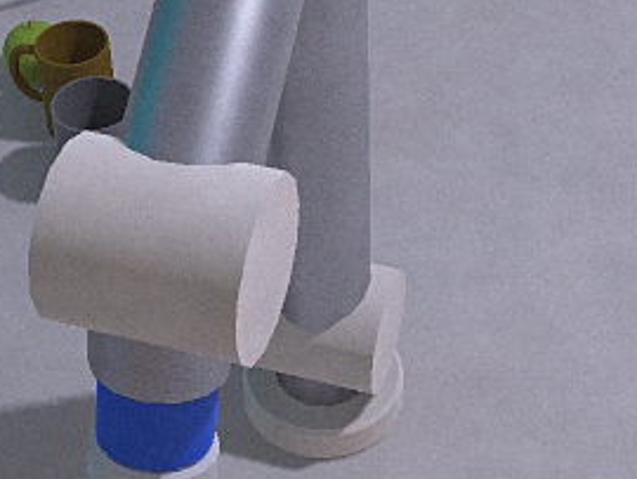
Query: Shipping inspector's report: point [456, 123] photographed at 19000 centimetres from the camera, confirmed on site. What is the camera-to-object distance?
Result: Roughly 161.3 centimetres. The 19000 centimetres figure must have the wrong number or unit.
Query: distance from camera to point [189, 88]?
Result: 81.7 centimetres
